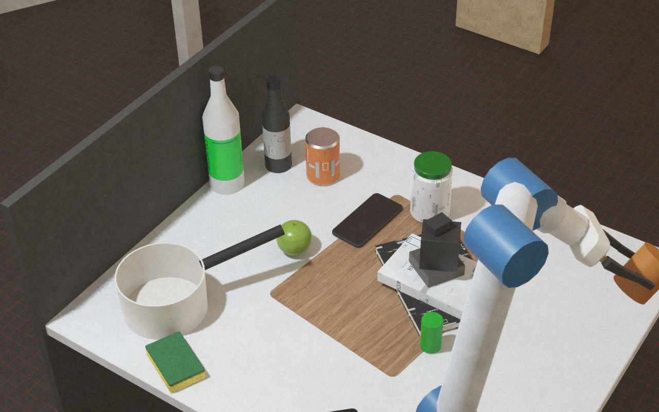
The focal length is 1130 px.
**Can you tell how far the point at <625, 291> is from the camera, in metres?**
1.81 metres.

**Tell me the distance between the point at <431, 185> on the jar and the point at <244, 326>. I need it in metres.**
0.47 metres.

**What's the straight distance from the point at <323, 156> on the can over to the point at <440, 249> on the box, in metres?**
0.4 metres.

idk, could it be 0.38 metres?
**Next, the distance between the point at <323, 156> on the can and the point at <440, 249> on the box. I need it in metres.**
0.4 metres.

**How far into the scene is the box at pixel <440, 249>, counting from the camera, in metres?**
2.13 metres.

